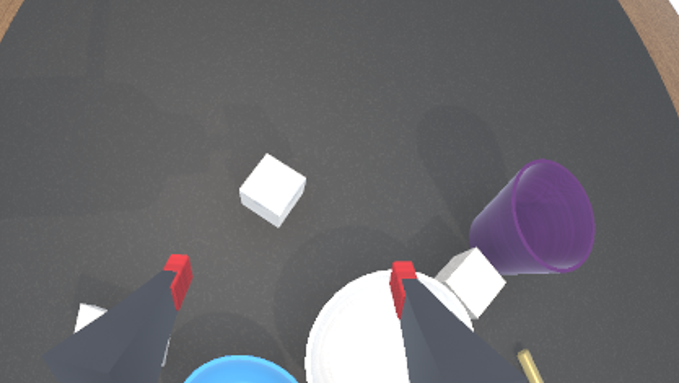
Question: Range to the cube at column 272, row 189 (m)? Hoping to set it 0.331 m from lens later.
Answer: The z-distance from the camera to the cube at column 272, row 189 is 0.252 m.

